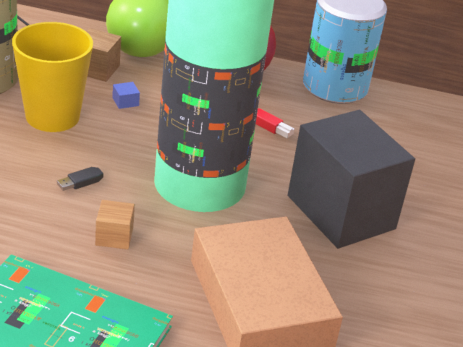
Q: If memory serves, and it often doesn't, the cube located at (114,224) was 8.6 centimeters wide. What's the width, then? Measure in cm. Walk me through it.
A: Distance: about 85.7 cm
Edges: (96, 222), (132, 226)
Size in the image = sqrt((132 - 96)^2 + (226 - 222)^2) = 36 px
Focal length: about 1000 px
True size = distance * size in the image / focal length = 85.7 * 36 / 1000 = 3.1 cm
